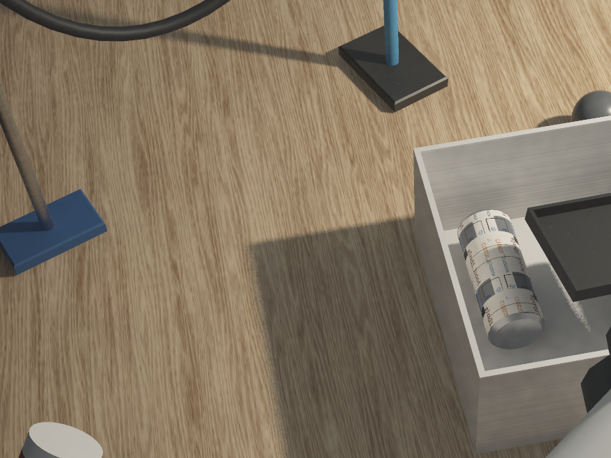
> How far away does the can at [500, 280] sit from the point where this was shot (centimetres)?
110.8 cm
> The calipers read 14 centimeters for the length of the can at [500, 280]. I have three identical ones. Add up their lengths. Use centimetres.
42 cm
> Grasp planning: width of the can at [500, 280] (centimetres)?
5.3 cm
